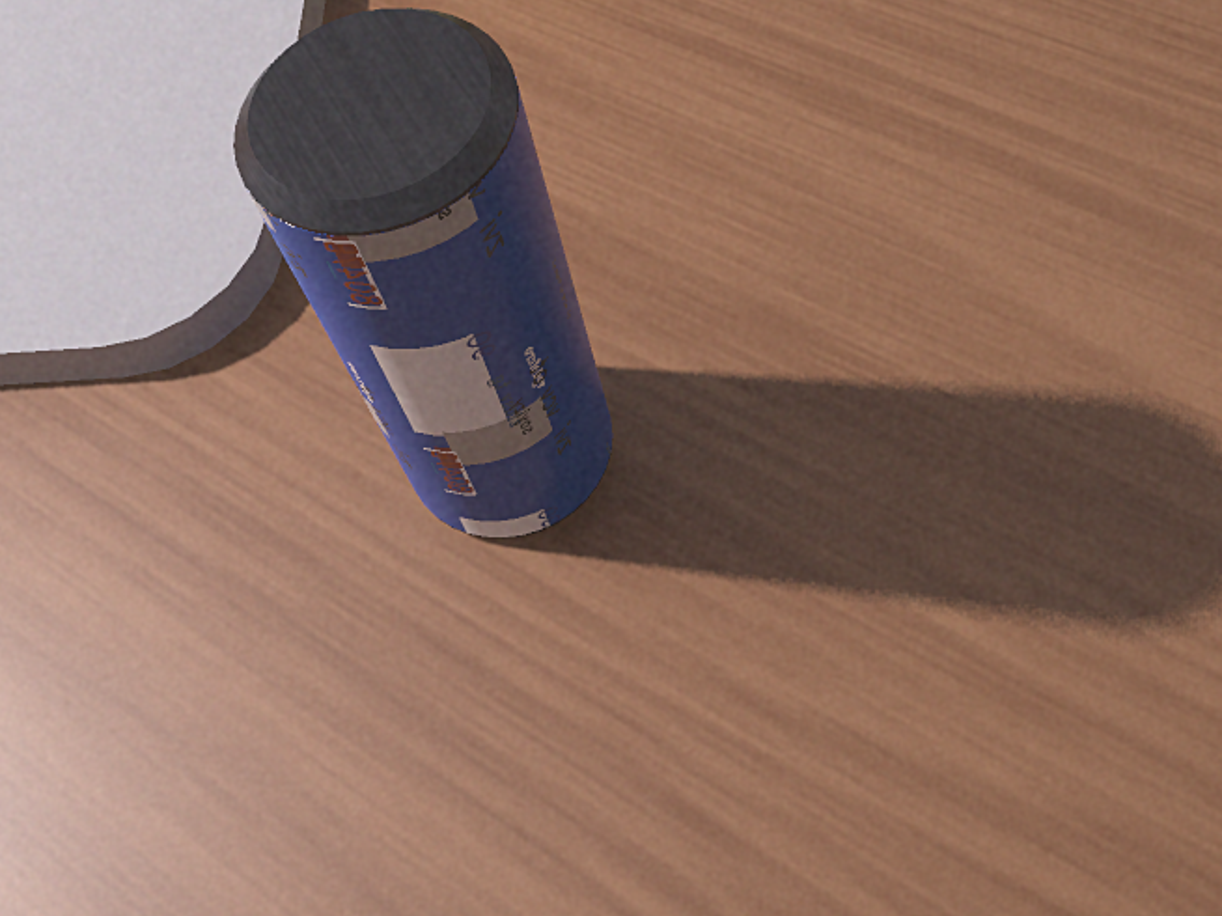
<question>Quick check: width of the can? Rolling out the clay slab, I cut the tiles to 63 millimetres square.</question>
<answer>50 millimetres</answer>
